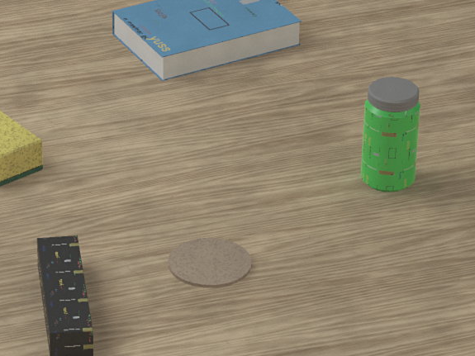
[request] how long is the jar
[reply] 0.4 feet.
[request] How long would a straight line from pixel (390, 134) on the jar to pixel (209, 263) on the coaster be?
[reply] 0.9 feet.
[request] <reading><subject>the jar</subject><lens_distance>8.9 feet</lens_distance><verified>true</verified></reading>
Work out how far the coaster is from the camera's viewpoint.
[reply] 8.6 feet.
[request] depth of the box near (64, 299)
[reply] 8.2 feet.
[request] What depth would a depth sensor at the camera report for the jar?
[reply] 8.9 feet.
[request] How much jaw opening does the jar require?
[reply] 0.2 feet.
